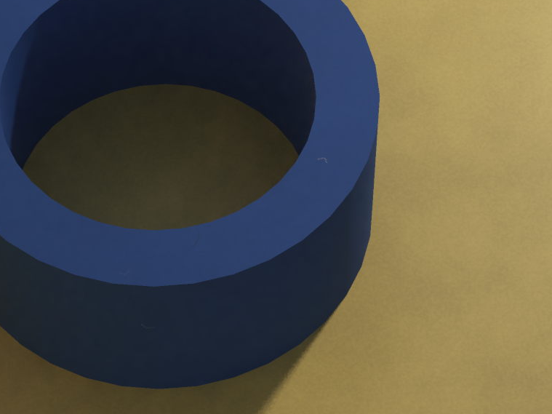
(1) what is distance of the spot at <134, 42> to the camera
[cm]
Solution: 69.5
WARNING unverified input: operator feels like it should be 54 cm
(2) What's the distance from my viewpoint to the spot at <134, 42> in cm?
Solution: 69.5
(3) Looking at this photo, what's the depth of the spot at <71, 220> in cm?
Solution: 63.2
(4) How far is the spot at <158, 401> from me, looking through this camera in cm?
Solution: 66.1
